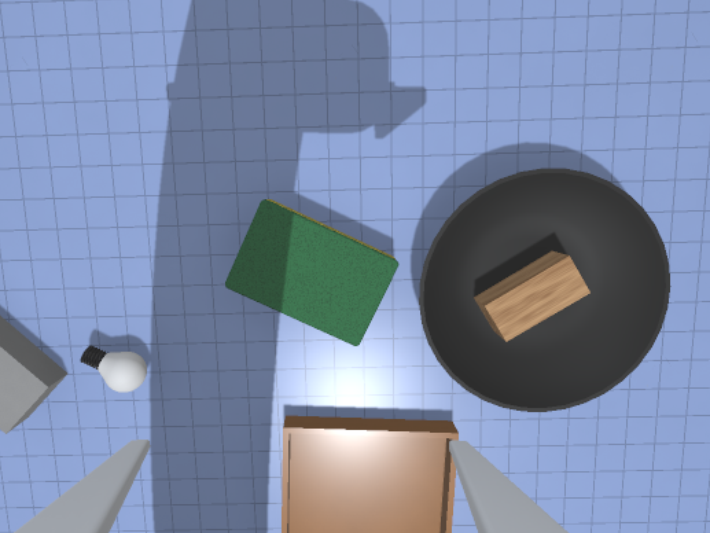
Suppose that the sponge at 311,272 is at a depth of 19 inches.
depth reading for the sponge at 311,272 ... 19 inches
